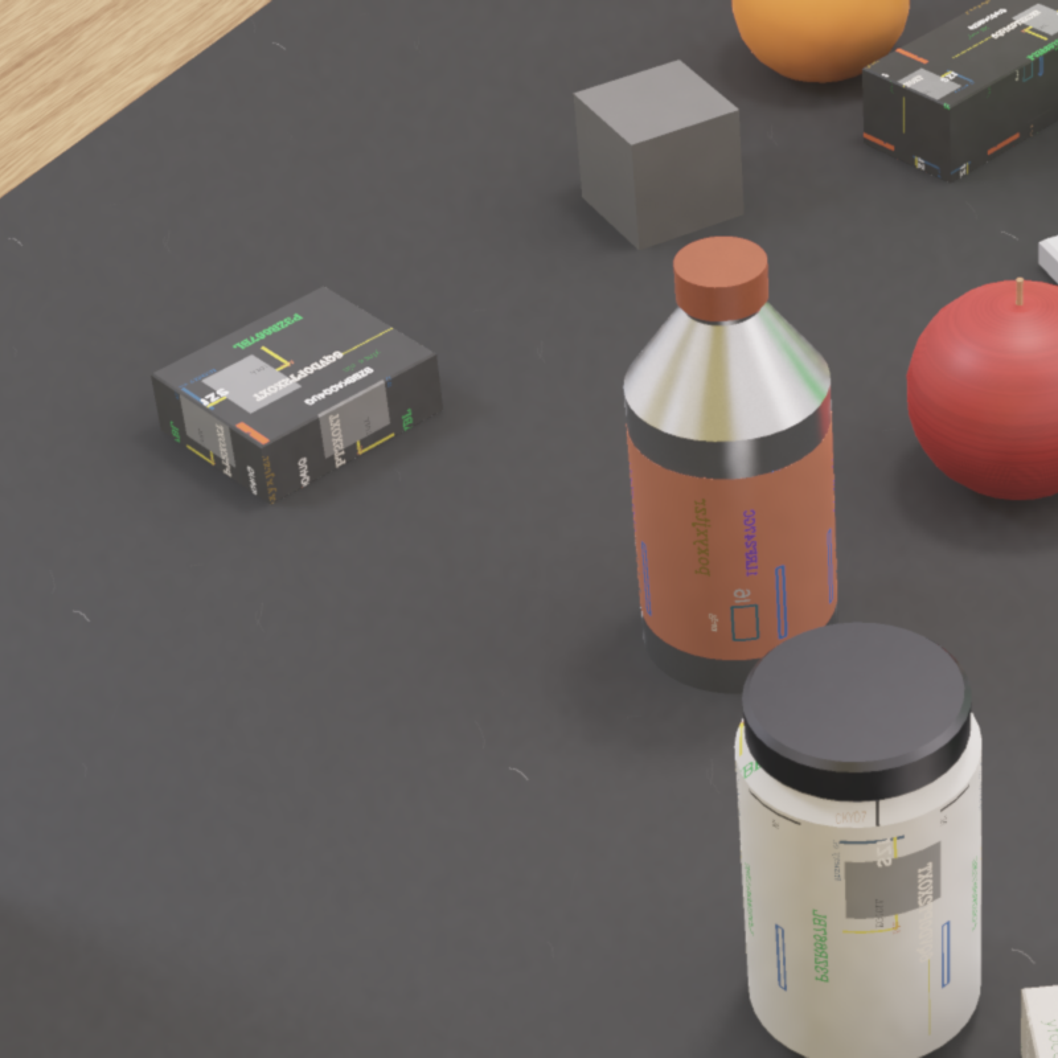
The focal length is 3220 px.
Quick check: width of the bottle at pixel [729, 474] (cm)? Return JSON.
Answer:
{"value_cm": 6.7}
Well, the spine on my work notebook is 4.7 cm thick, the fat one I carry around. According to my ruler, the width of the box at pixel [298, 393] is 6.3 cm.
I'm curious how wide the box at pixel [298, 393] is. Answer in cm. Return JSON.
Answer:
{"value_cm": 6.3}
